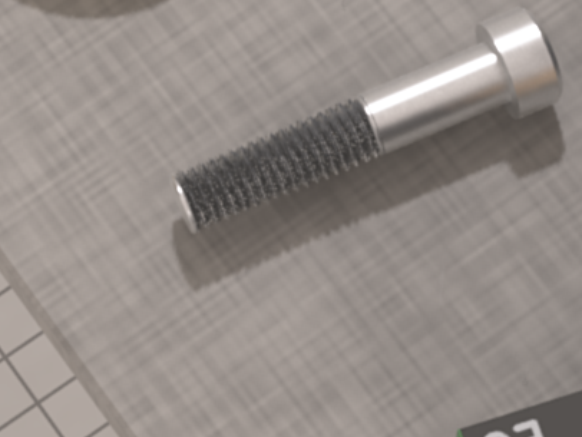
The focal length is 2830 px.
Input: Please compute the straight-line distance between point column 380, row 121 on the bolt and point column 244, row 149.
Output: ~4.1 centimeters
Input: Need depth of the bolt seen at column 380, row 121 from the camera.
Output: About 82.9 centimeters from the camera.
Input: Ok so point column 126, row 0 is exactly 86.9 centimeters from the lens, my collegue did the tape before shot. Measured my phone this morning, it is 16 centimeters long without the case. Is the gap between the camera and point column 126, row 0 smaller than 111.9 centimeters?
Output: yes
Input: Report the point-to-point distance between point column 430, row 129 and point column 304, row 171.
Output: Straight line: 4 centimeters.
